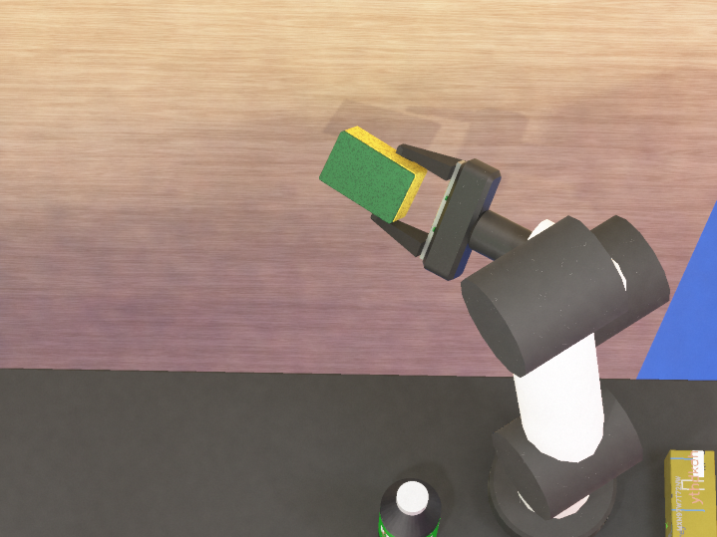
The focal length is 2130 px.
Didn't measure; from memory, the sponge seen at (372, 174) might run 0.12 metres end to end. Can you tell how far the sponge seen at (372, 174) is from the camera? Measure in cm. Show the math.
Physical span: about 9.3 cm
Edge pixels: (332, 149), (413, 200)
Span in pixels = sqrt((413 - 332)^2 + (200 - 149)^2) = 96 px
Distance = focal length * physical span / span in pixels = 2130 * 9.3 / 96 = 206.3 cm
